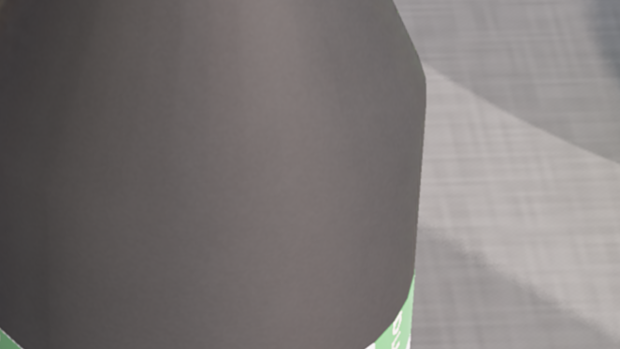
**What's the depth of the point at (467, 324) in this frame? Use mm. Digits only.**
774

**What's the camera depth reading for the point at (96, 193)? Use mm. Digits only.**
499

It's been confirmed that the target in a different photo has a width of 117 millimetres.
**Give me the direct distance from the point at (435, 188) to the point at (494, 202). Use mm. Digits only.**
16

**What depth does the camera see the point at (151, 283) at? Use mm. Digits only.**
505

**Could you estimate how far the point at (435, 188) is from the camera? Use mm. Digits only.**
816

